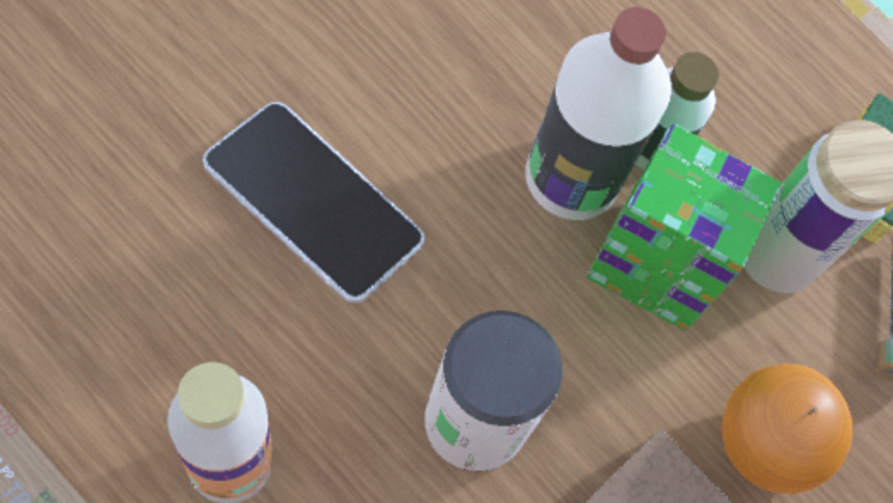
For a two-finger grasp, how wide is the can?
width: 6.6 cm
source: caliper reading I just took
6.6 cm.
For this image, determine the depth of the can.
Approx. 68.3 cm.
